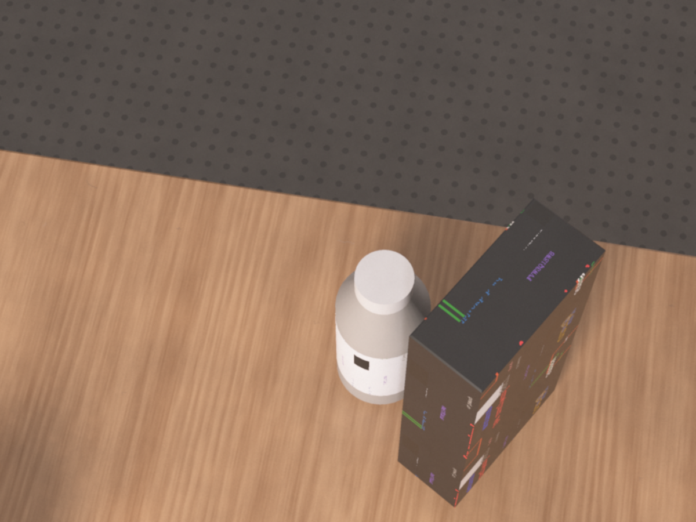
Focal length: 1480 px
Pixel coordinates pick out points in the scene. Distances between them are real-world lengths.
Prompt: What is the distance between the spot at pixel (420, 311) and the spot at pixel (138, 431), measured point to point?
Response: A straight line from the spot at pixel (420, 311) to the spot at pixel (138, 431) would be 0.185 m long.

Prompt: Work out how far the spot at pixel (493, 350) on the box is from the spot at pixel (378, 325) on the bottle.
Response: Measured in 3D, the distance from the spot at pixel (493, 350) on the box to the spot at pixel (378, 325) on the bottle is 0.114 m.

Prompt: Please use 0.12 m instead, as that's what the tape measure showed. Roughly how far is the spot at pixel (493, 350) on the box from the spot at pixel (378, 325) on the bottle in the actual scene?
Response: The 3D distance between the spot at pixel (493, 350) on the box and the spot at pixel (378, 325) on the bottle comes to 0.12 m.

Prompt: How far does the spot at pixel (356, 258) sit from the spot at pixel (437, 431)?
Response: As the crow flies, the spot at pixel (437, 431) to the spot at pixel (356, 258) is 0.185 m.

